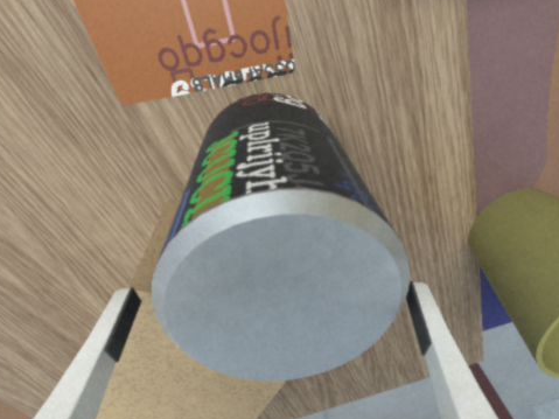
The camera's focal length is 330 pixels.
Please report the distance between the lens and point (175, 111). 17 cm
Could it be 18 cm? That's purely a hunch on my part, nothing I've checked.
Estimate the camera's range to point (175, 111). 17 cm
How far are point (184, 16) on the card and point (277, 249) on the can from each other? 12.2 cm
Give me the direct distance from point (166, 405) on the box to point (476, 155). 22.6 cm
